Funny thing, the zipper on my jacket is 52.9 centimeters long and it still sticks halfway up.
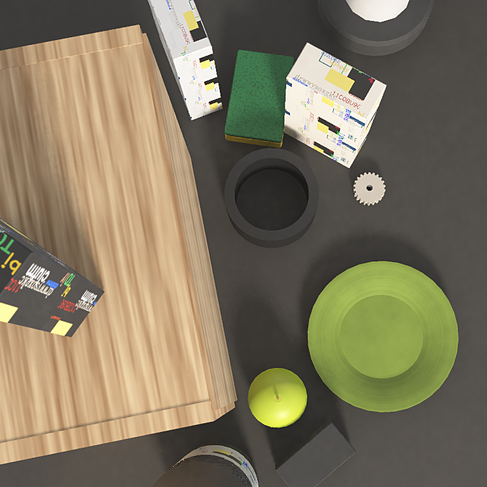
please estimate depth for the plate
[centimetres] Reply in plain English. Roughly 91.5 centimeters.
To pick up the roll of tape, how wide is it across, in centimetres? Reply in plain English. roughly 9.5 centimeters
